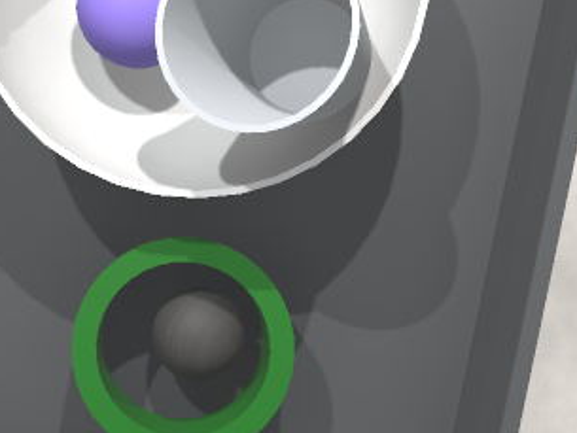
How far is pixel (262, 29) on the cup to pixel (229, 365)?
15.2 cm
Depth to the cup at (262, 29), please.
54.2 cm
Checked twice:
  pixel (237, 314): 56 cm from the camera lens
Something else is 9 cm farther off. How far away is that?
65 cm
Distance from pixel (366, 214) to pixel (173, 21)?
15.6 cm
